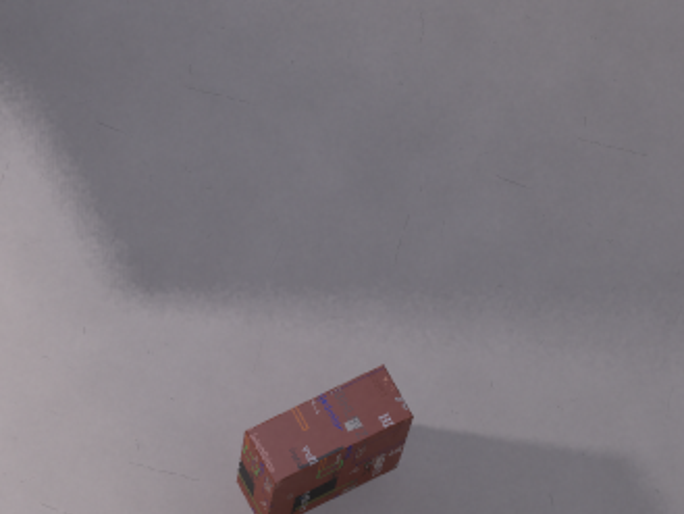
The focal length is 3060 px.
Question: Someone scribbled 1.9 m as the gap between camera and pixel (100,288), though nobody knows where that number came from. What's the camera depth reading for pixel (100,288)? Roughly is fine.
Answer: 1.6 m.

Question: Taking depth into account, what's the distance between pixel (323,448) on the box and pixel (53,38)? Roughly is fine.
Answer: 0.3 m.

